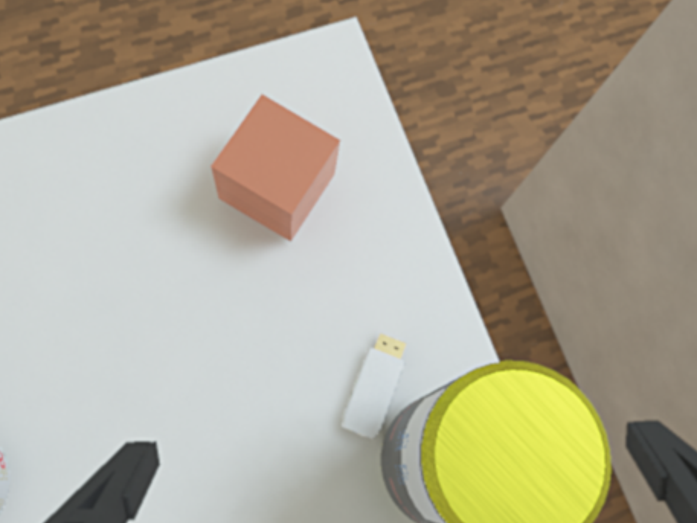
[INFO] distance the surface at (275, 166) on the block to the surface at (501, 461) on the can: 174 mm
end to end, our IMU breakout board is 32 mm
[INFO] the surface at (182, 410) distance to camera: 369 mm
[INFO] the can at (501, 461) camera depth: 254 mm
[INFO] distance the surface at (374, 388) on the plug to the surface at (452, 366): 43 mm
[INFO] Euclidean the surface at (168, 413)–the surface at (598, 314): 643 mm
